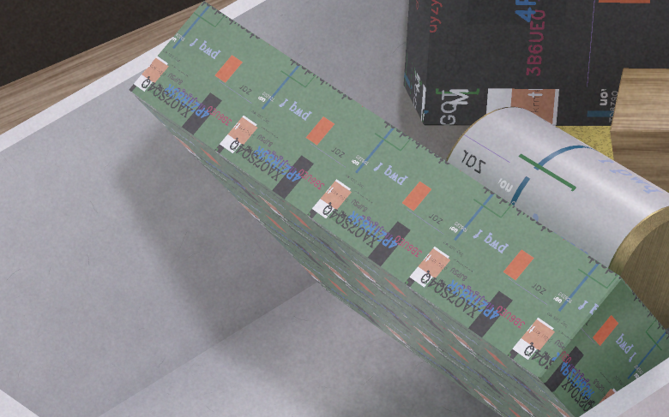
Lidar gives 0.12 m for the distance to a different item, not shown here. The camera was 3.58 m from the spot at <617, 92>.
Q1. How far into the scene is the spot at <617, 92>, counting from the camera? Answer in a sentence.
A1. It's 3.58 m, as stated.

